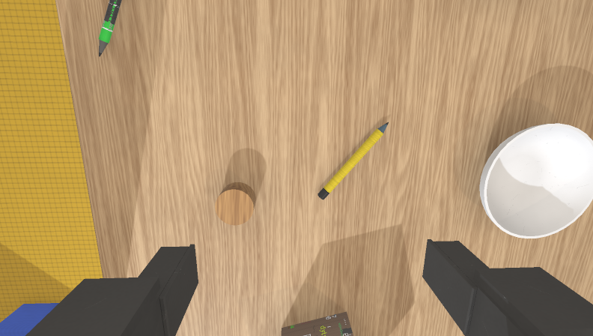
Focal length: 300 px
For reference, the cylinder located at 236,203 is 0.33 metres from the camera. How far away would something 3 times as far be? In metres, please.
0.99 metres.
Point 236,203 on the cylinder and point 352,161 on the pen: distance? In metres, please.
0.14 metres.
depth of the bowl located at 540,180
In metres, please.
0.363 metres.
